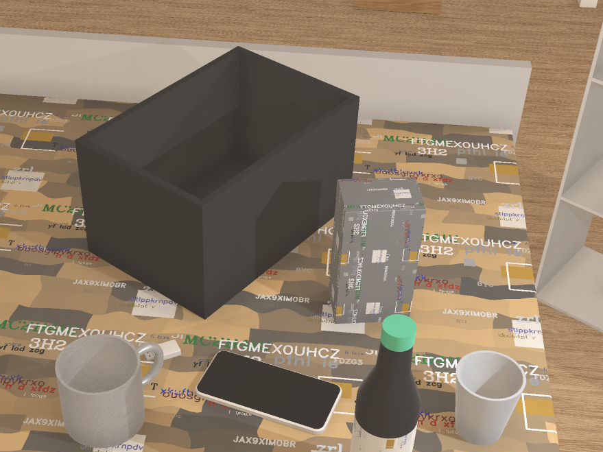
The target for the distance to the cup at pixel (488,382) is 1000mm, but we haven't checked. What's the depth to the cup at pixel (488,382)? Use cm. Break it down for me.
Real size ≈ 6.5 cm
Endpoints: (455, 383), (512, 411)
Apparent size = √((512 - 455)² + (411 - 383)²) = 64 px
Focal length ≈ 1030 px
Depth = focal length · real size / apparent size = 1030 · 6.5 / 64 = 104.6 cm
